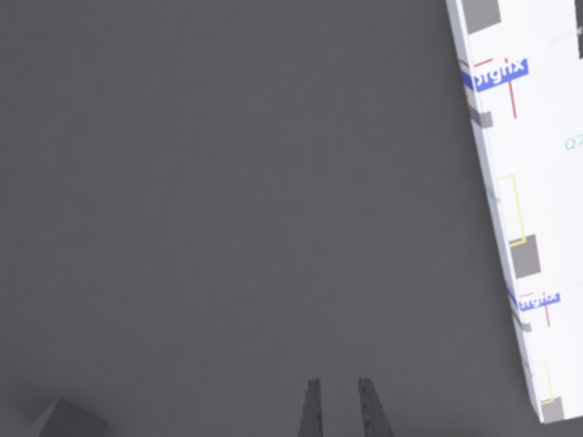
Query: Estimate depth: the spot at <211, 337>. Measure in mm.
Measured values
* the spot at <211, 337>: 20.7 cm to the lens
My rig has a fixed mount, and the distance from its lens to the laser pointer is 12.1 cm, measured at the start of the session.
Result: 207 mm
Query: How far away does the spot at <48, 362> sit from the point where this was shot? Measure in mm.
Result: 217 mm
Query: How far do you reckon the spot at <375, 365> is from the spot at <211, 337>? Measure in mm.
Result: 78 mm
